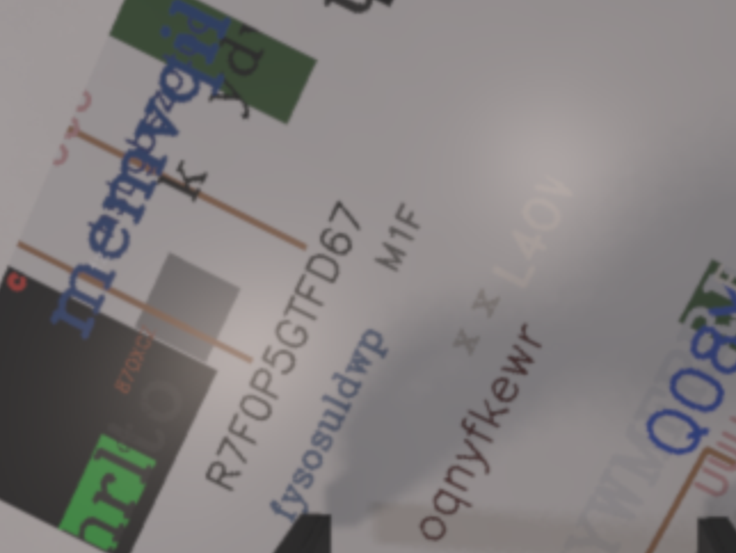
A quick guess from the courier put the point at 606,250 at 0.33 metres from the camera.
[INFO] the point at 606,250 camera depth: 0.15 metres
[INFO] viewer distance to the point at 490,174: 0.15 metres
